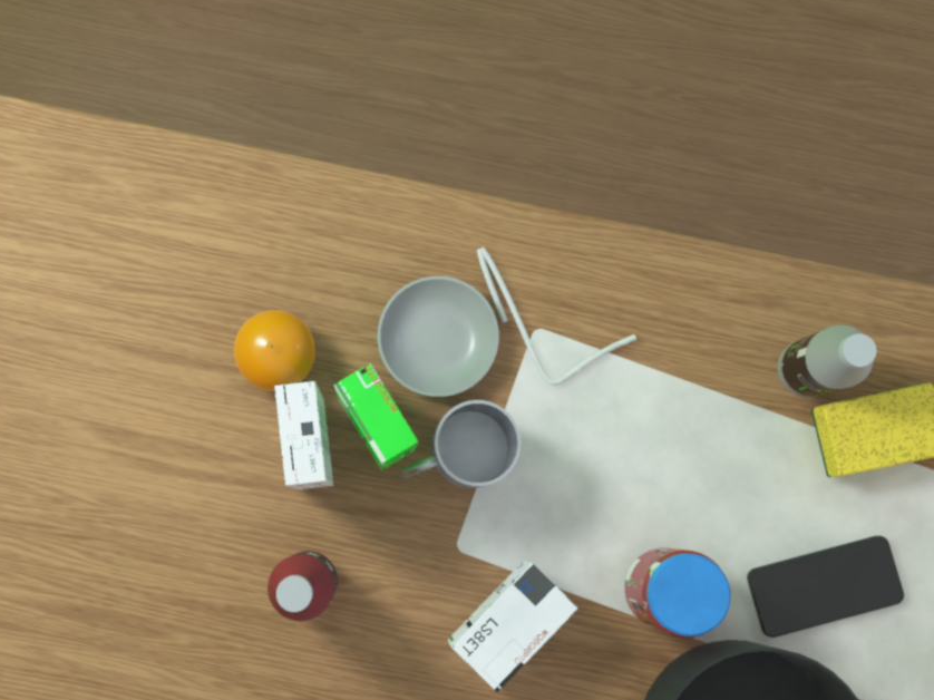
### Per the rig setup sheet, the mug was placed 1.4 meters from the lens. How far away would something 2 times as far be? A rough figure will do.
2.8 meters

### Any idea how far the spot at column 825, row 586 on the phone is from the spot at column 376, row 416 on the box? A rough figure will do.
0.5 meters

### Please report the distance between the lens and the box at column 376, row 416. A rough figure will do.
1.2 meters

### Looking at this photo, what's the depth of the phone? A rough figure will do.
1.4 meters

